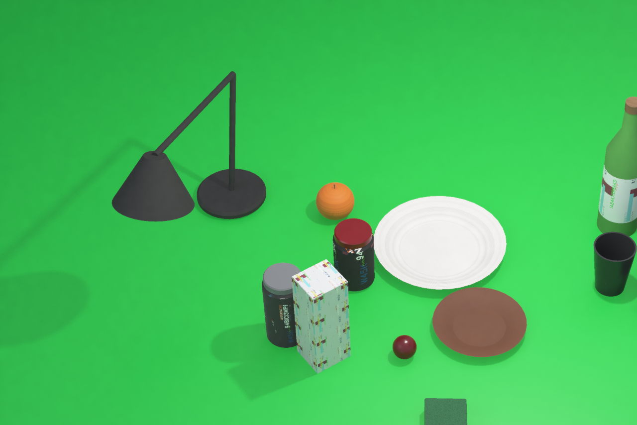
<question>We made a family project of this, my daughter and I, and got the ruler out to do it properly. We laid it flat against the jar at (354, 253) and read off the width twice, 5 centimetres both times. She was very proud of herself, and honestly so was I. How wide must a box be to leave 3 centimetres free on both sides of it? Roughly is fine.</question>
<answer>11 centimetres</answer>
